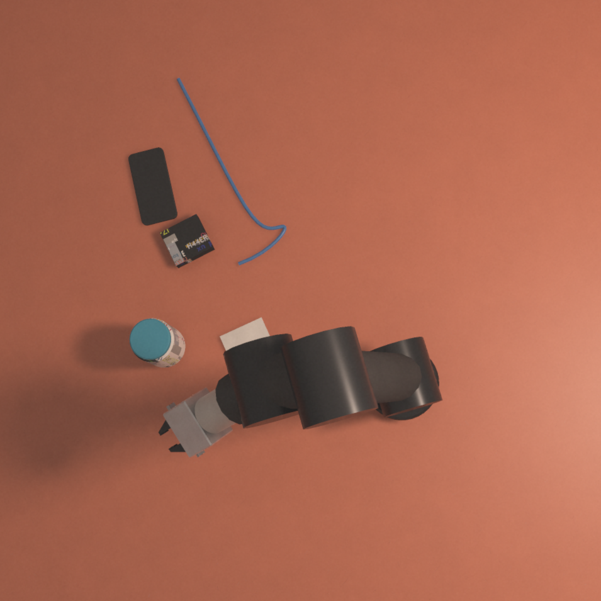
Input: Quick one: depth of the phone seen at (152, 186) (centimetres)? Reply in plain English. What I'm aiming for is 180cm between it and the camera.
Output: It's roughly 187 cm from the lens.
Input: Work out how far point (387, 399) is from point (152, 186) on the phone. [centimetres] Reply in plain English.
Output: Around 67 cm.
